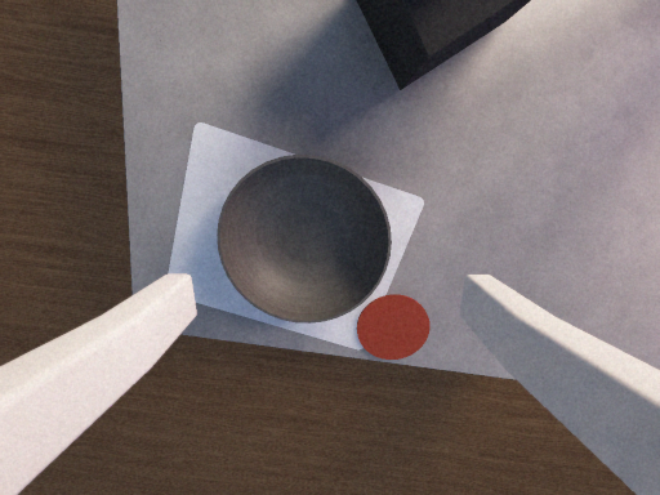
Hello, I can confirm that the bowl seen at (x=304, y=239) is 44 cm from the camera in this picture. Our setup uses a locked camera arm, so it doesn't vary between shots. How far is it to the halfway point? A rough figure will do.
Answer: 22 cm
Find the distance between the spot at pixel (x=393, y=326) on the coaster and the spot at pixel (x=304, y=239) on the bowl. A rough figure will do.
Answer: approx. 21 cm
